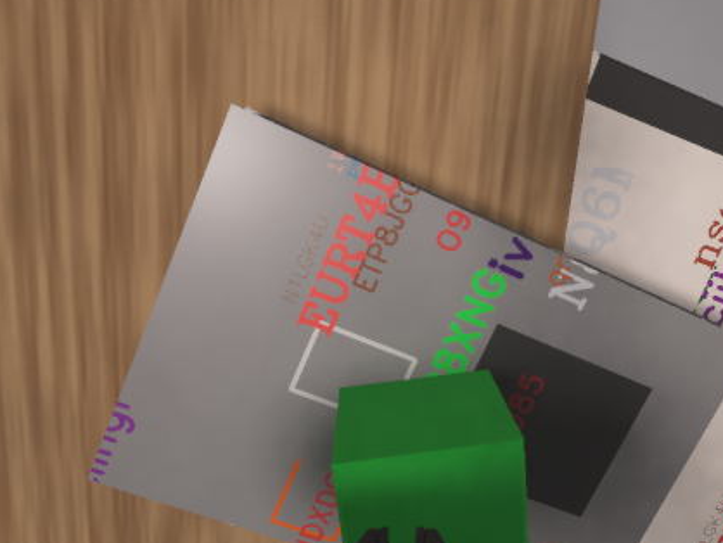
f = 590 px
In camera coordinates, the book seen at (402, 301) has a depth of 18.4 cm.
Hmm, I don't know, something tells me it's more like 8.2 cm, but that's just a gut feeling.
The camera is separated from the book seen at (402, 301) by 18.4 cm.
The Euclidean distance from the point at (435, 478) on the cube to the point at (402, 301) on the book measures 5.8 cm.
